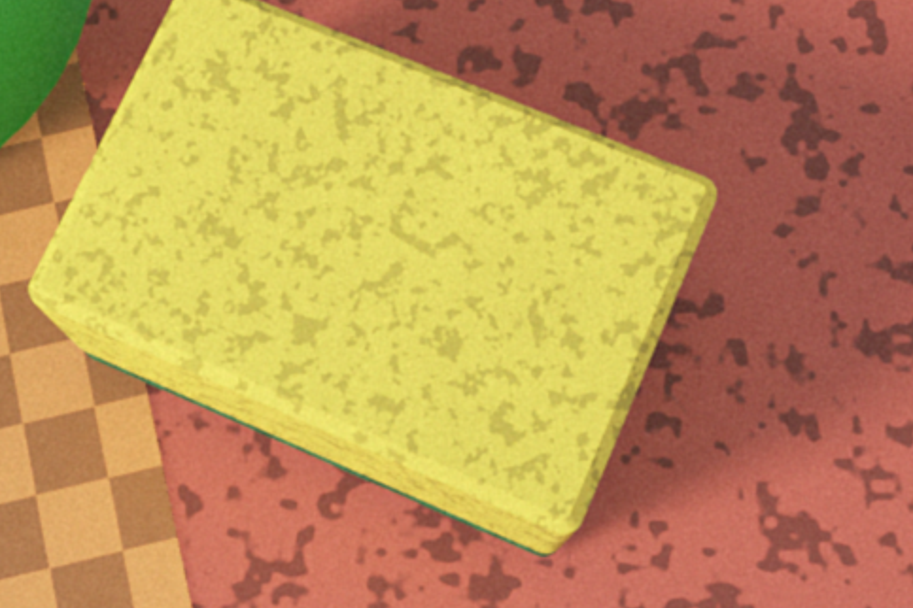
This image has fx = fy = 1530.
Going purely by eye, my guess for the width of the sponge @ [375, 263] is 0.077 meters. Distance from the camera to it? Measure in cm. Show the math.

Actual size ≈ 8.6 cm
Edges: (100, 143), (641, 375)
Size in pixels = √((641 − 100)² + (375 − 143)²) = 589 px
Distance = focal length × actual size ÷ size in pixels = 1530 × 8.6 ÷ 589 = 22.3 cm
